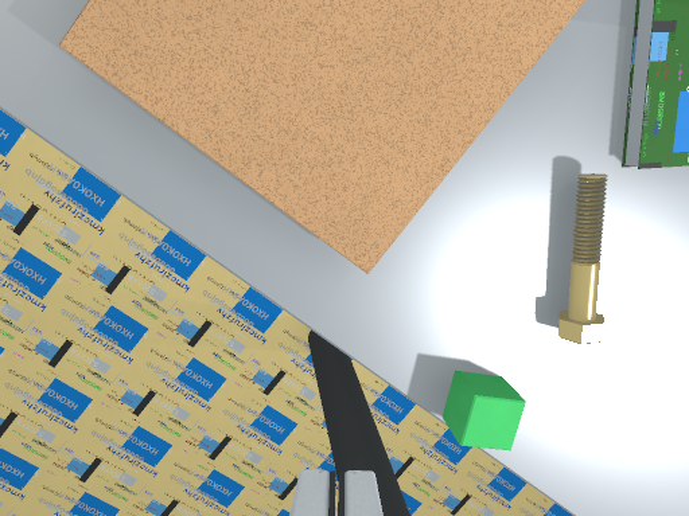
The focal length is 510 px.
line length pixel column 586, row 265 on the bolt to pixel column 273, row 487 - 1.32 meters
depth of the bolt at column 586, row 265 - 0.37 meters
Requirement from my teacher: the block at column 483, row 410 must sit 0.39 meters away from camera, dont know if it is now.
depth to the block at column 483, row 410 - 0.36 meters
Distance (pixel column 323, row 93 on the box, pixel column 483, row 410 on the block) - 0.24 meters
